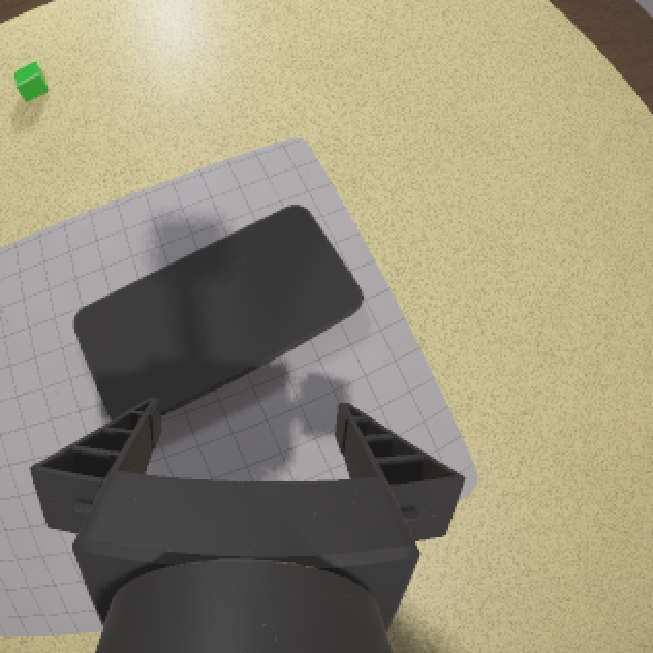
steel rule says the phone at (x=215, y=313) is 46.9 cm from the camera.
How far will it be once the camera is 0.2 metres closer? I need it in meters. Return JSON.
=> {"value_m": 0.269}
